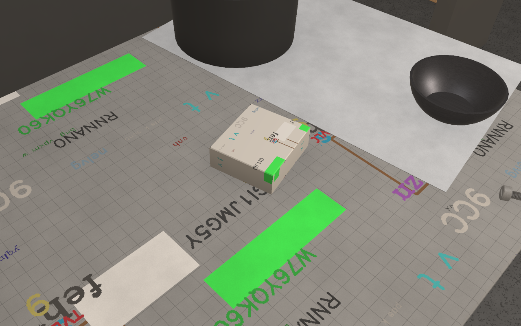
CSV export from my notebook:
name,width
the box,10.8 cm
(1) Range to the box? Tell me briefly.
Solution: 70.5 cm.
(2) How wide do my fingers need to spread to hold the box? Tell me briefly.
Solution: 10.8 cm
